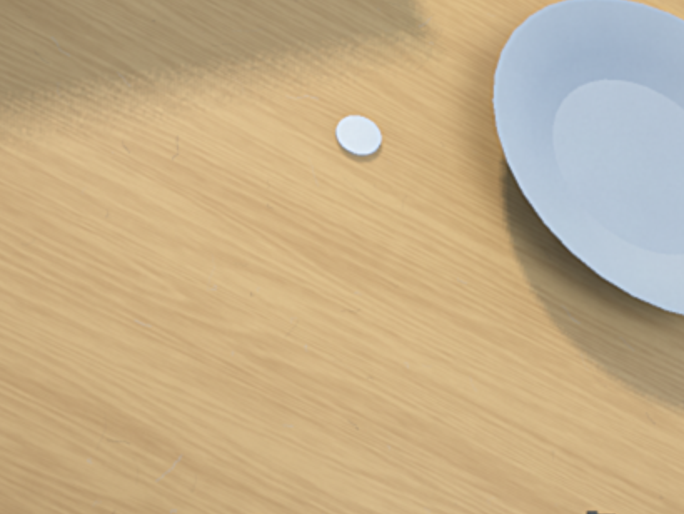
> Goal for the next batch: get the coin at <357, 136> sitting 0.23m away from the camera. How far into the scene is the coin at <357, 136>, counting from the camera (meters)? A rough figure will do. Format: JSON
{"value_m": 0.3}
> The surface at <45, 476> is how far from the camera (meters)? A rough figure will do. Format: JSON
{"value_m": 0.23}
